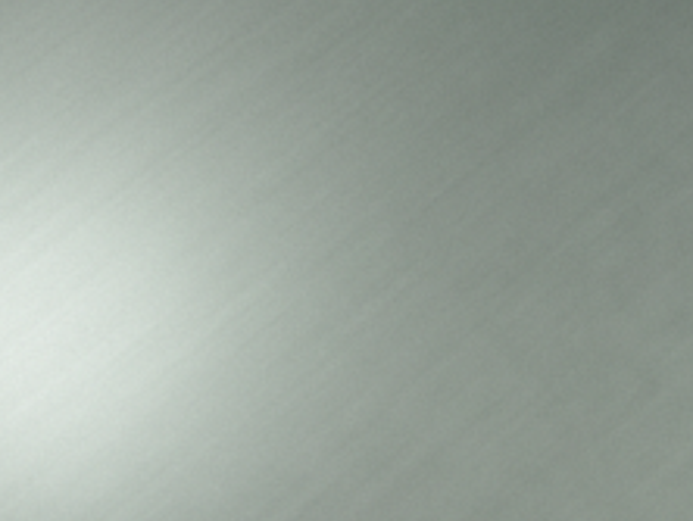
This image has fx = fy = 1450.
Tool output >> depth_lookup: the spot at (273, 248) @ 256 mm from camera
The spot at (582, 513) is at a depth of 265 mm.
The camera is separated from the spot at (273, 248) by 256 mm.
